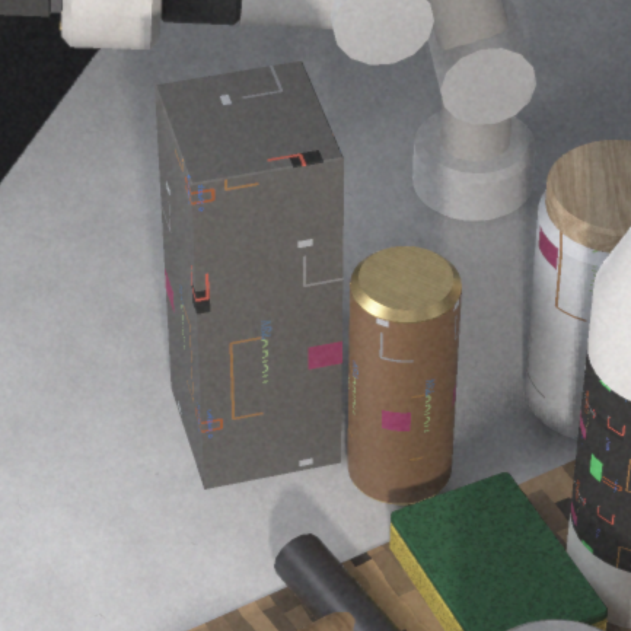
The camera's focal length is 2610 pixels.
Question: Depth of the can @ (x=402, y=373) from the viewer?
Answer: around 1.24 m

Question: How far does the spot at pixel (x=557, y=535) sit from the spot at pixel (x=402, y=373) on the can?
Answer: around 0.12 m

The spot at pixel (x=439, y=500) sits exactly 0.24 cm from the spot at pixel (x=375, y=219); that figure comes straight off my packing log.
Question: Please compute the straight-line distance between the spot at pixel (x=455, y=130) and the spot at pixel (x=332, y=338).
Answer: around 0.22 m

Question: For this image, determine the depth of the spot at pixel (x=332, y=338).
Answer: around 1.27 m

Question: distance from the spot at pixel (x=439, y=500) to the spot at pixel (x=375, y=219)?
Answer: 0.24 cm can't be right. It looks like about 0.24 m.

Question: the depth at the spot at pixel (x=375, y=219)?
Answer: around 1.47 m

